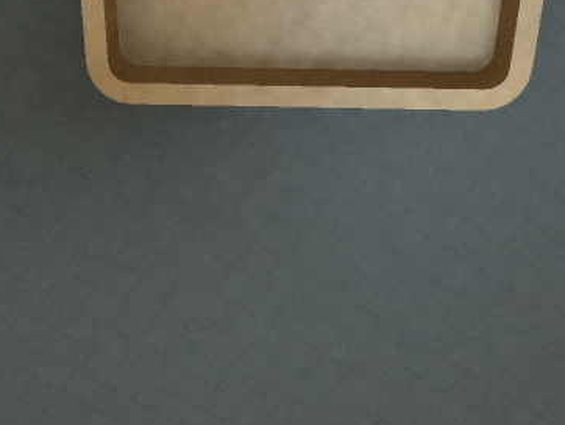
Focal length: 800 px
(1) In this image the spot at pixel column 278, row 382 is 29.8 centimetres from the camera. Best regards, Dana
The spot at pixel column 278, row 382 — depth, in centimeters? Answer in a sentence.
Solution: The camera sees the spot at pixel column 278, row 382 at a depth of 29.8 centimetres.
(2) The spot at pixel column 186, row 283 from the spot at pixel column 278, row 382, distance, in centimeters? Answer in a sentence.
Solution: The distance from the spot at pixel column 186, row 283 to the spot at pixel column 278, row 382 is 5.3 centimetres.
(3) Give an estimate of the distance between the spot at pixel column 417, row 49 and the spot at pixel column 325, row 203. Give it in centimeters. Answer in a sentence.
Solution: The vector from the spot at pixel column 417, row 49 to the spot at pixel column 325, row 203 has a length of 5.9 centimetres.
